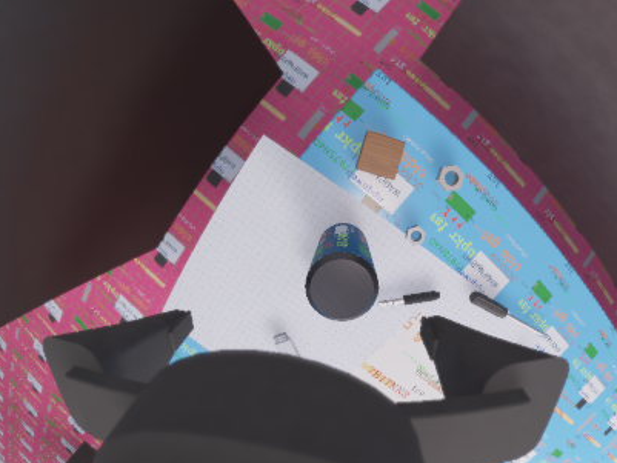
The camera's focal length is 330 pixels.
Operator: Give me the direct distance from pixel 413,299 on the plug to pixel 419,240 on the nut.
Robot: About 67 mm, straight-line.
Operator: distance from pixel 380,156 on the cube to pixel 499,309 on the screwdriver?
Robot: Approximately 230 mm.
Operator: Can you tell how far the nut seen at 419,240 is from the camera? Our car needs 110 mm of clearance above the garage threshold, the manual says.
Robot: Maybe 340 mm.
